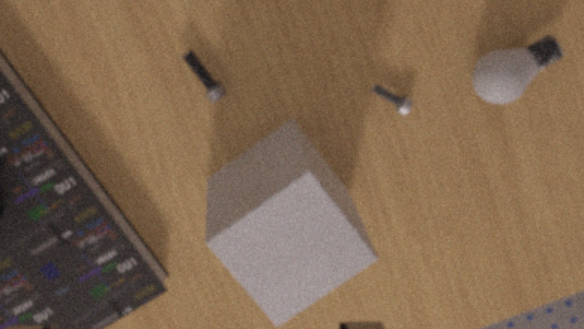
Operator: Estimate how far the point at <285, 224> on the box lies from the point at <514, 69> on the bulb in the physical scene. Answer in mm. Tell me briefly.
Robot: Straight line: 161 mm.
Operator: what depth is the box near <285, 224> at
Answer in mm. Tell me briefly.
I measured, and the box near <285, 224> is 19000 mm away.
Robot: 19000 mm can't be right. It looks like about 379 mm.
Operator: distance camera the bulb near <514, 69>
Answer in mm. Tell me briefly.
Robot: Depth: 426 mm.
